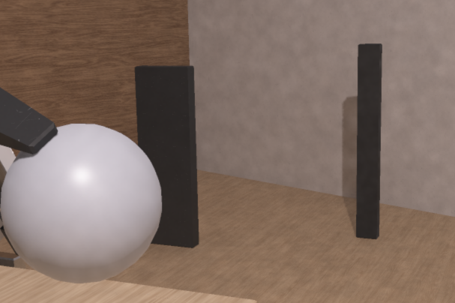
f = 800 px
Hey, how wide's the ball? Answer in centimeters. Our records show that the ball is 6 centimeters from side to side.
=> The span of the ball from edge to edge is 6 centimetres.
